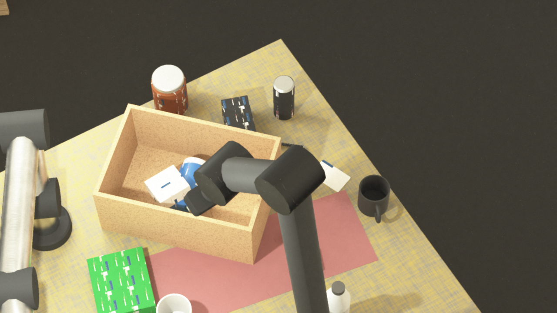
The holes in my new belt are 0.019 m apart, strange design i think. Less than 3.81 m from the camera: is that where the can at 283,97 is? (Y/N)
Y
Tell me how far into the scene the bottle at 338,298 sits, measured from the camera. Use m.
2.8 m
